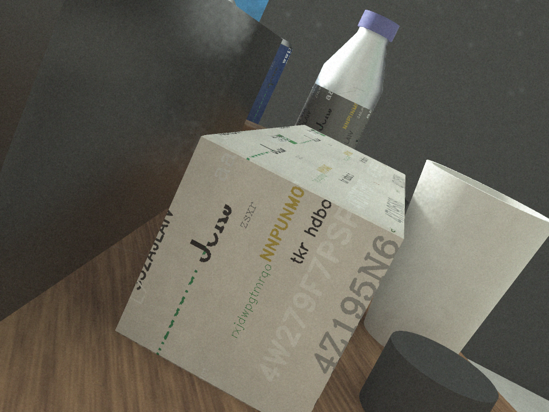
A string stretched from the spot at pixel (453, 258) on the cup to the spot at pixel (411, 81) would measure 247cm.
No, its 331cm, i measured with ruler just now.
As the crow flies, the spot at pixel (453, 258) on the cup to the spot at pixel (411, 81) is 331cm.
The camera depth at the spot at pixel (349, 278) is 27cm.
